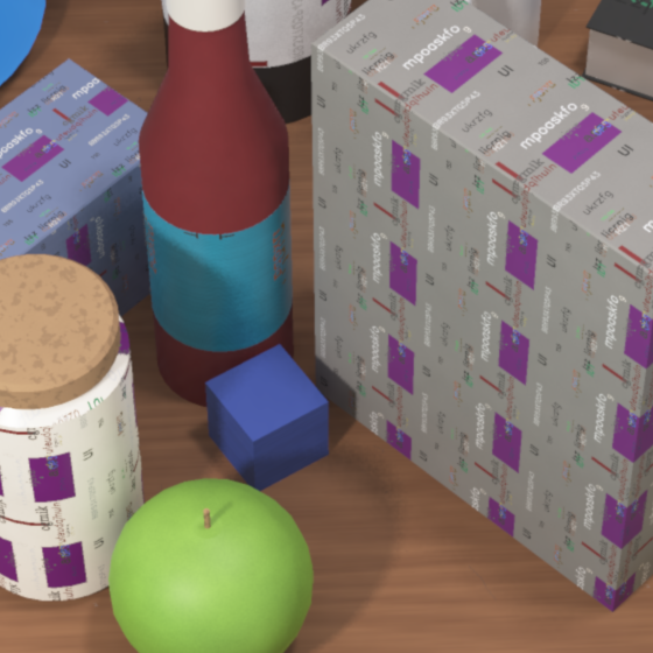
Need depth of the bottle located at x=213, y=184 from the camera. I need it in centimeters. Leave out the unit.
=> 110.6
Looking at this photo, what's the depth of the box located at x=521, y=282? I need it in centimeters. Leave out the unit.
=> 104.9
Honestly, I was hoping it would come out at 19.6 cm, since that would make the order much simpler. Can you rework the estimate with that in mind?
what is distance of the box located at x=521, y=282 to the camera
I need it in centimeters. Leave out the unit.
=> 104.9
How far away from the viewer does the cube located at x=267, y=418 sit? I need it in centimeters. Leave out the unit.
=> 116.7
